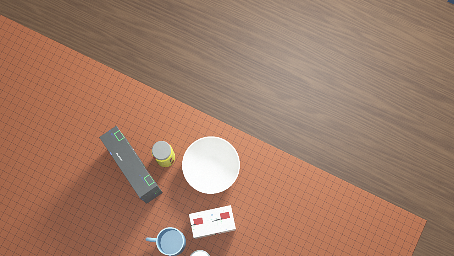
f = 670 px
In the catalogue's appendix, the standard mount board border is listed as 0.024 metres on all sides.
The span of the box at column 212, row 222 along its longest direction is 0.12 metres.
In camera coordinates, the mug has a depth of 2.02 metres.
